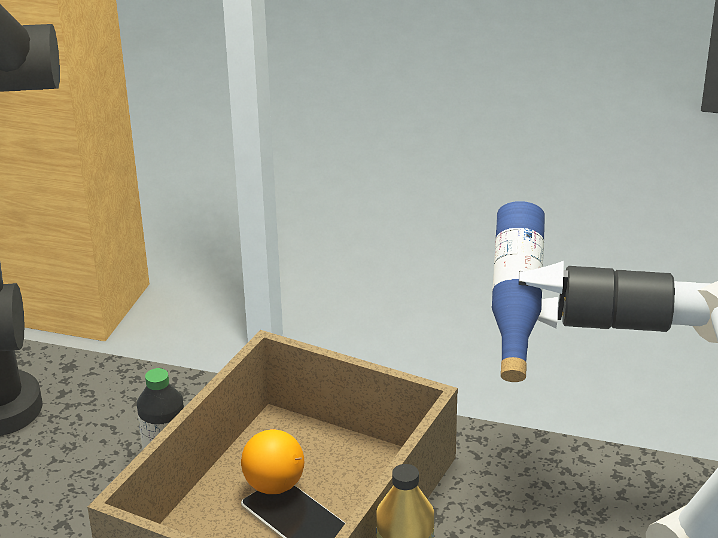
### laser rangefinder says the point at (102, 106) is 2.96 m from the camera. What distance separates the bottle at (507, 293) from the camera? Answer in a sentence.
It's 1.52 m away.

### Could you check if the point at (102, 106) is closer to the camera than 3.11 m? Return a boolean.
True

